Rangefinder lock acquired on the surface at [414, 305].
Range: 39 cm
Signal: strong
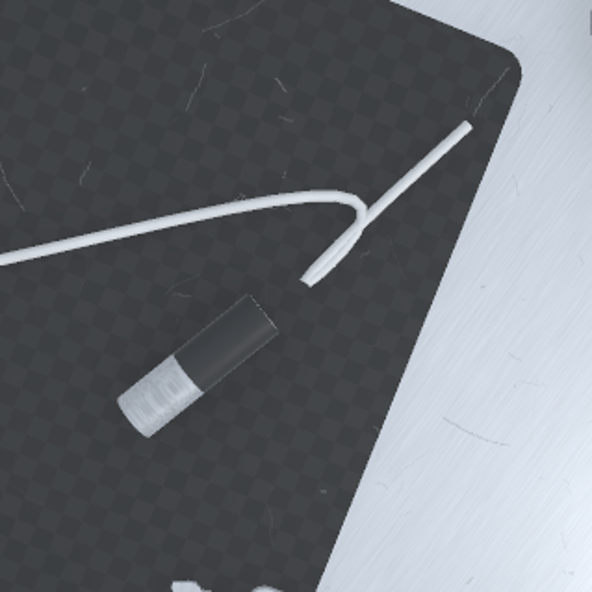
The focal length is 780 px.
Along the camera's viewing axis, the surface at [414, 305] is 39 cm out.
